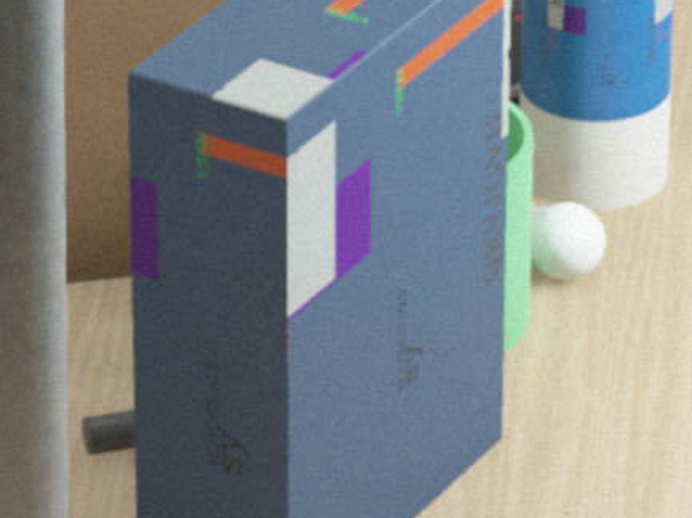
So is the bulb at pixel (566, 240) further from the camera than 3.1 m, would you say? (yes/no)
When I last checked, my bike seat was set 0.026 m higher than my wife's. no
